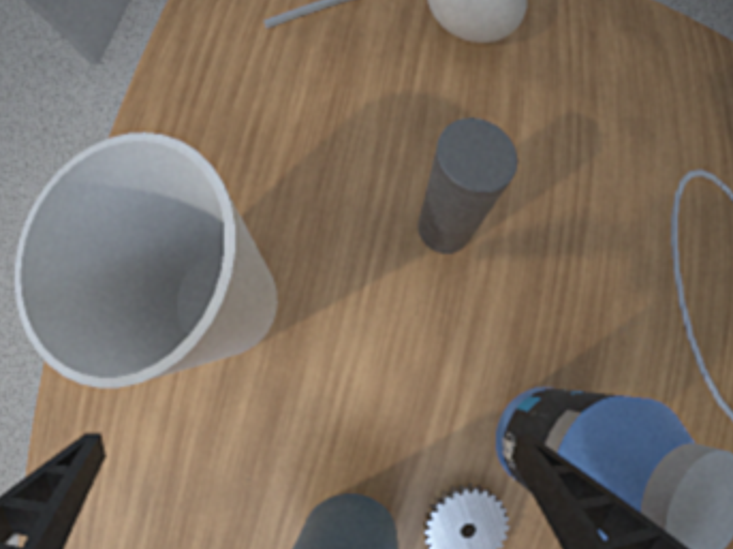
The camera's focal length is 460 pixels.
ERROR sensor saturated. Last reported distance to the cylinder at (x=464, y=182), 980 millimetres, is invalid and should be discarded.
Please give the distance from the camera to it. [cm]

roughly 15.3 cm

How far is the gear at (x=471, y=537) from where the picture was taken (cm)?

roughly 19.7 cm

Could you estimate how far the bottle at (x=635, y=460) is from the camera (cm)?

roughly 10.8 cm

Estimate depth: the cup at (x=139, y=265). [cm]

roughly 19.6 cm

